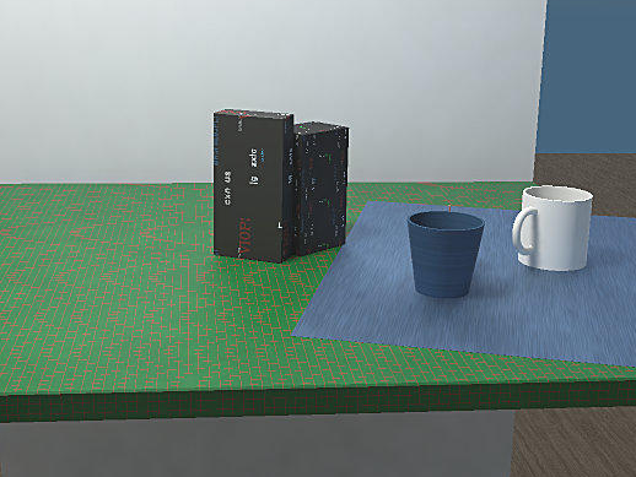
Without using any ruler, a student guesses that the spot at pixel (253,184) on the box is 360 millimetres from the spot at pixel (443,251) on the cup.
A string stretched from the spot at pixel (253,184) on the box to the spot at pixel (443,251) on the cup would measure 268 millimetres.
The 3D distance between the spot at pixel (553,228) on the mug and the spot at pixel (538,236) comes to 22 millimetres.
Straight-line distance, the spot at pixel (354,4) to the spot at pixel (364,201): 346 millimetres.
